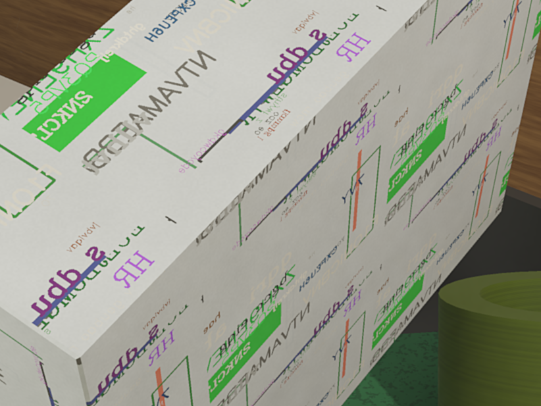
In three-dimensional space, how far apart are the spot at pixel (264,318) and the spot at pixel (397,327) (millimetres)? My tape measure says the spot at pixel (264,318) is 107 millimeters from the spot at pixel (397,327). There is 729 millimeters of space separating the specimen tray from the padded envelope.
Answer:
107
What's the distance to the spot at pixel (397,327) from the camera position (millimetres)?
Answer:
408
